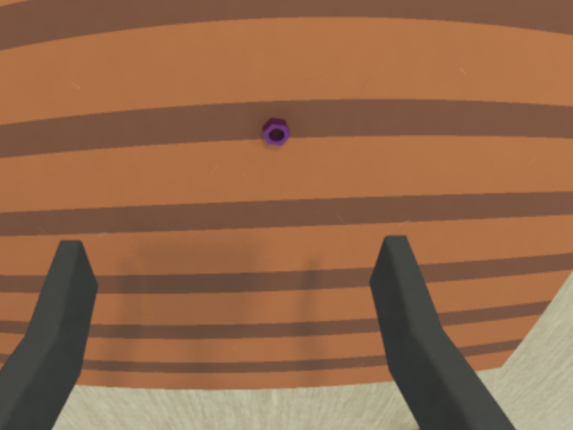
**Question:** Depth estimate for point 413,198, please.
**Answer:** 21.6 cm

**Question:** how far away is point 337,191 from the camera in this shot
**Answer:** 21 cm

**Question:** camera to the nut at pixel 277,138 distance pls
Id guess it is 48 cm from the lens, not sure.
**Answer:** 18.4 cm

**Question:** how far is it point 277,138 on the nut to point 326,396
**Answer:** 234.5 cm

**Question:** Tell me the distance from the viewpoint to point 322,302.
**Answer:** 27.1 cm

